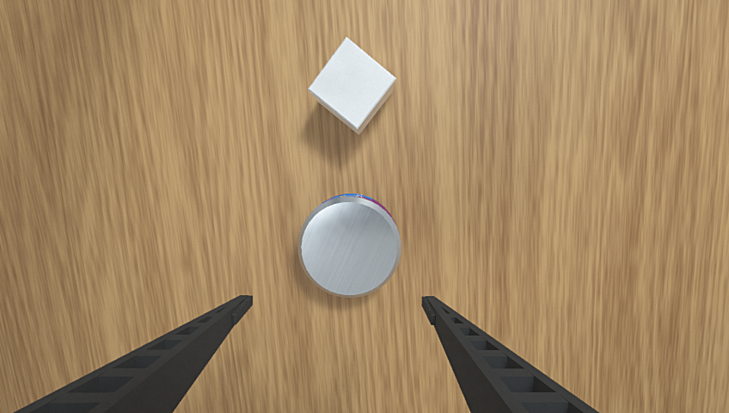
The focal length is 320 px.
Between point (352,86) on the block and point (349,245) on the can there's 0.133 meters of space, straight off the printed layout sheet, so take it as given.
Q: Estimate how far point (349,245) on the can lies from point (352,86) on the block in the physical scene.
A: 0.133 meters
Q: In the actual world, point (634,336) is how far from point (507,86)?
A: 0.289 meters
